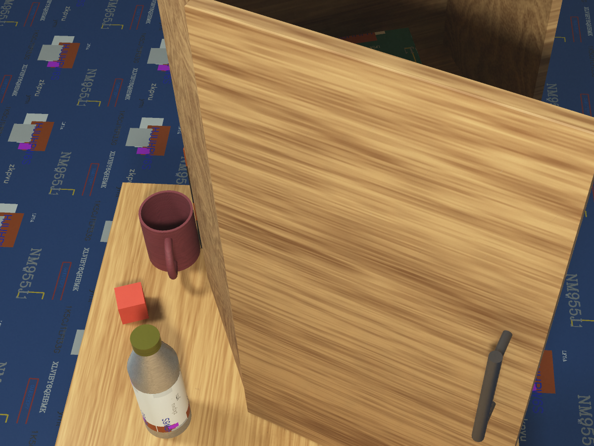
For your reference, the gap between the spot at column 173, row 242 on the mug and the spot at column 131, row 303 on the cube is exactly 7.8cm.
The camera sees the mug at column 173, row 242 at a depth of 107.3cm.
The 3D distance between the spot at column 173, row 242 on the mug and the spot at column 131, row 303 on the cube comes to 7.8cm.
